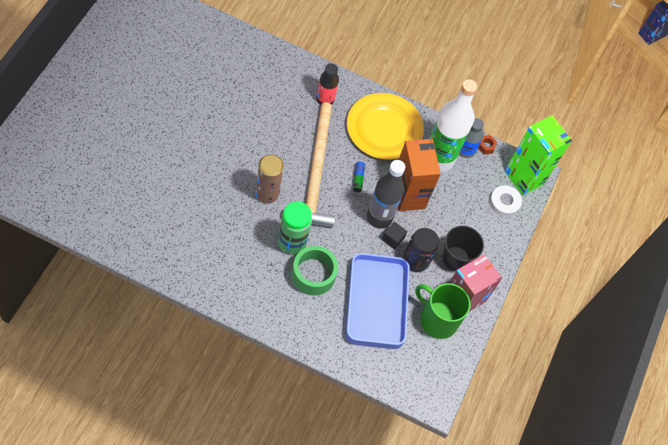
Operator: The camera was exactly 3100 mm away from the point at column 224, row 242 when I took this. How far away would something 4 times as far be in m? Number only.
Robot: 12.4
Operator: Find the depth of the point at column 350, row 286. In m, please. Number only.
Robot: 3.04
